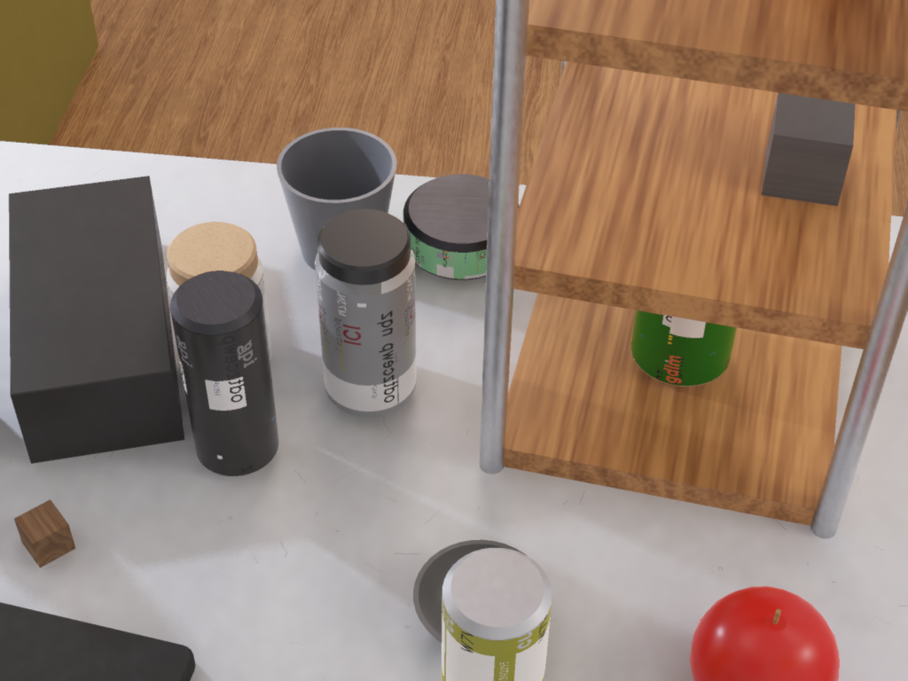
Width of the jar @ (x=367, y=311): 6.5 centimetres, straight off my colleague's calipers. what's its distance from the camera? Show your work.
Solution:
Real size ~ 6.5 cm (given)
Edge pixels: (318, 314), (415, 311)
Size in pixels = sqrt((415 - 318)**2 + (314 - 311)**2) = 97 px
Focal length ~ 1470 px
Distance from the camera = focal length * real size / size in pixels = 1470 * 6.5 / 97 = 98.5 cm
